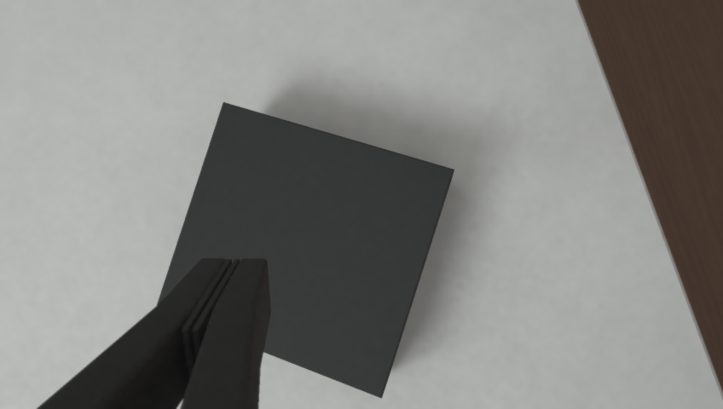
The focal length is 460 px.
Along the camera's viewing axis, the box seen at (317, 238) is 209mm out.
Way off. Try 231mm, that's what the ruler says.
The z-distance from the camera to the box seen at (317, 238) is 231mm.
